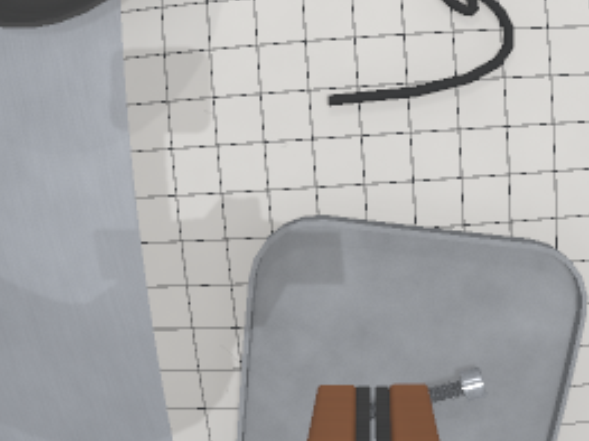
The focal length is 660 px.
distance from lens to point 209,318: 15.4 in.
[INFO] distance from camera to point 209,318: 15.4 in
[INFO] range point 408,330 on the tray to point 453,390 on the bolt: 1.7 in
